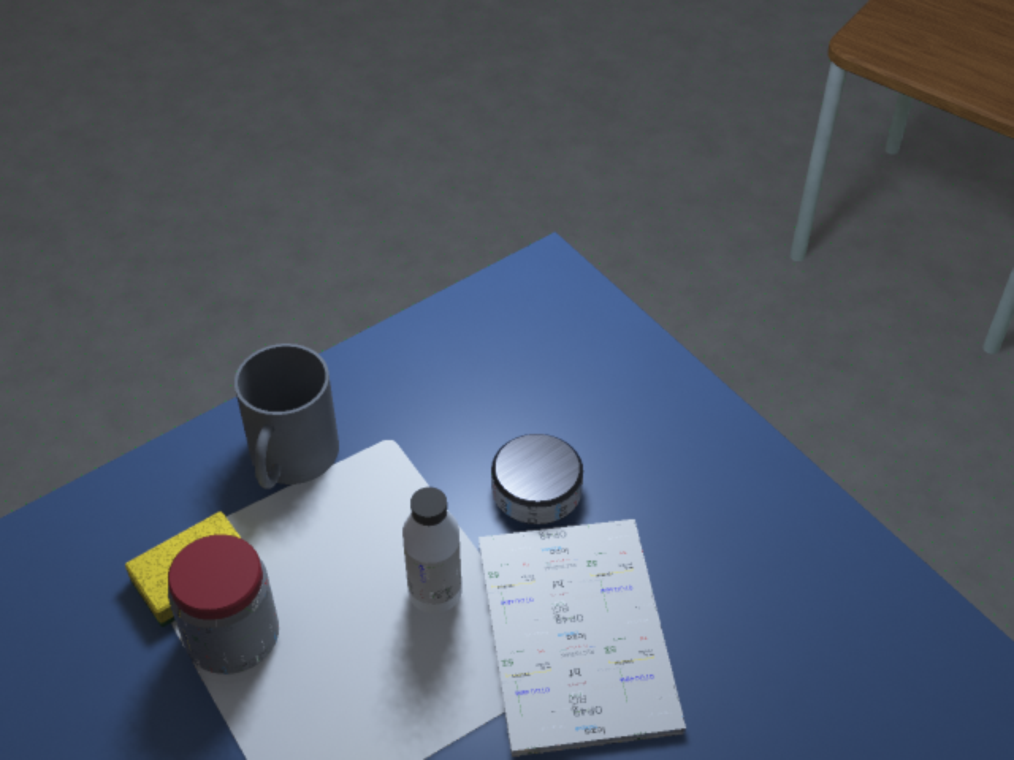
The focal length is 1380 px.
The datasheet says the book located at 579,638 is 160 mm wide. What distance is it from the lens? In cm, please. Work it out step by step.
Physical size = 16.0 cm (your figure)
Edge pixels: (496, 648), (659, 623)
Apparent size = √((659 − 496)² + (648 − 623)²) = 165 px
Distance = focal length × physical size / apparent size = 1380 × 16.0 / 165 = 133.8 cm
